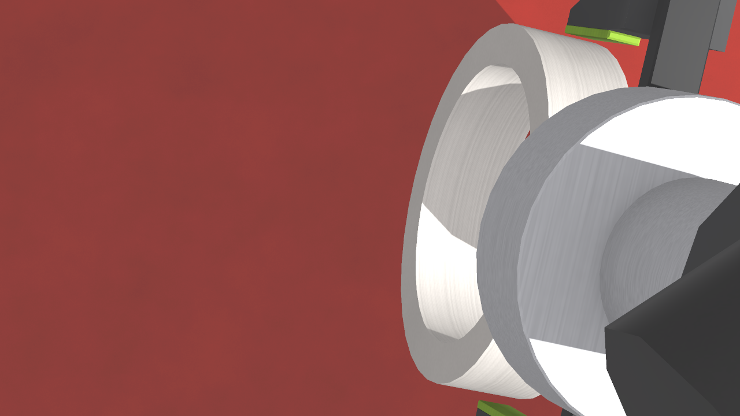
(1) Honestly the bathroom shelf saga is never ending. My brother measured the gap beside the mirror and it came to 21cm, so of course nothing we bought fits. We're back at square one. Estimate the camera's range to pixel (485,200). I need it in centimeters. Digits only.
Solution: 64.7
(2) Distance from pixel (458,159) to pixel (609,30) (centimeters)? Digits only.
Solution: 9.4
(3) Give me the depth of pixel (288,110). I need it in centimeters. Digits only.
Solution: 151.7
